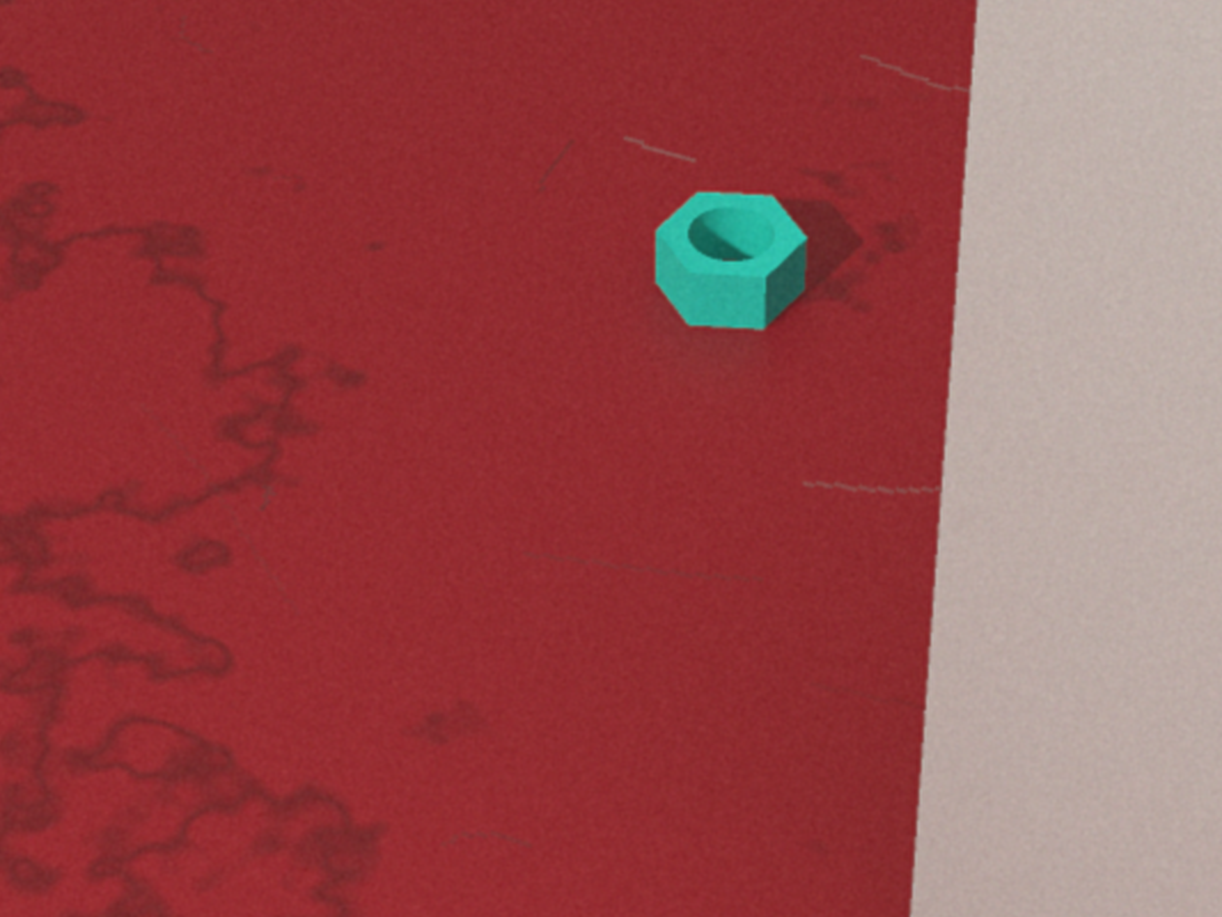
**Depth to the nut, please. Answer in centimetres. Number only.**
51

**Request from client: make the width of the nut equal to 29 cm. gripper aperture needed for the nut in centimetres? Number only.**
2

